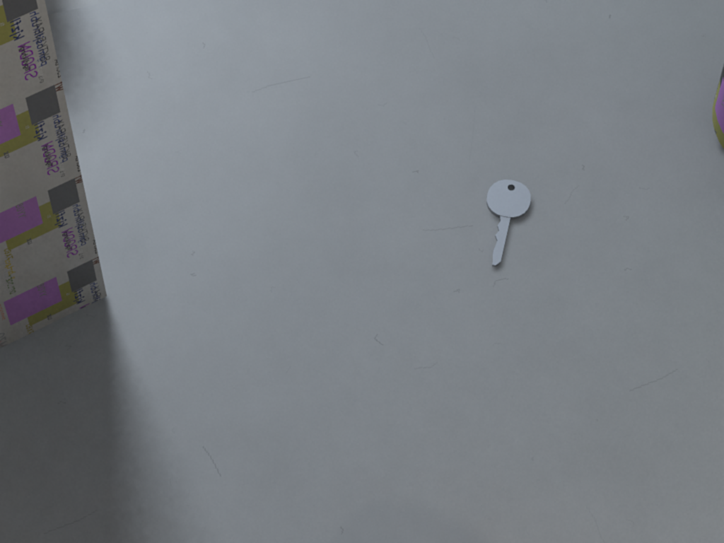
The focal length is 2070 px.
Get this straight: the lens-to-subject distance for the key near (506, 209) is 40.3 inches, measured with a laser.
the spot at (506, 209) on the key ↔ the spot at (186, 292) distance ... 6.4 inches.
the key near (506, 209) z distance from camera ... 40.3 inches.
